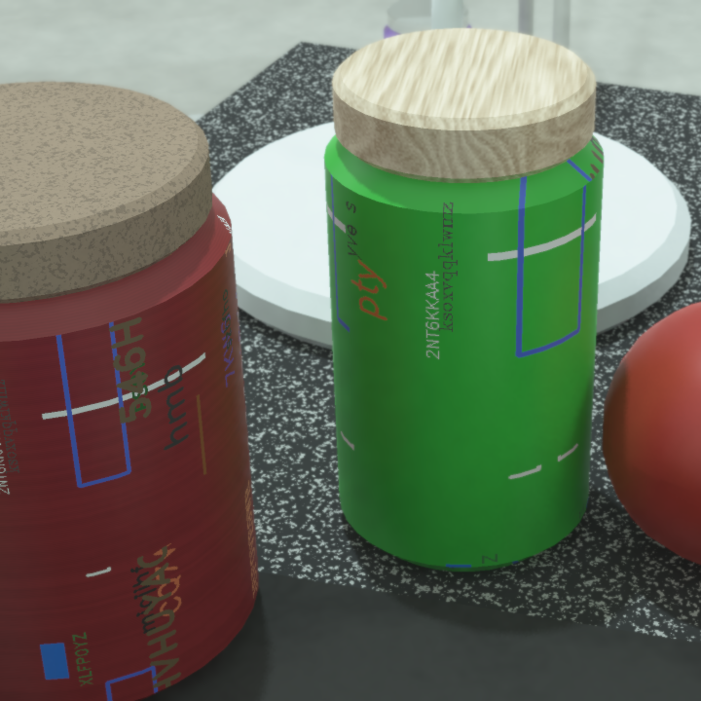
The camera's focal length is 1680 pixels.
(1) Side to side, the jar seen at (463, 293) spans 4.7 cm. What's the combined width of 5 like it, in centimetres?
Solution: That would be 23.5 cm.
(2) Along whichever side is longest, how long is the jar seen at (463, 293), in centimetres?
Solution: 9.8 cm end to end.
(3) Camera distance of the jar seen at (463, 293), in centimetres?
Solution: That's 27.9 cm.
